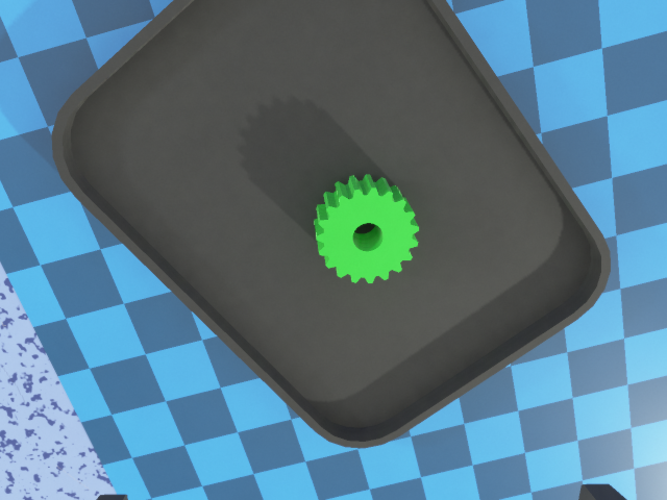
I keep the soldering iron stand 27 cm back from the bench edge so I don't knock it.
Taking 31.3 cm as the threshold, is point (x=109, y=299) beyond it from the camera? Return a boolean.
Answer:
False
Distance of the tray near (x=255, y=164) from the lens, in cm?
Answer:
Approximately 22.9 cm
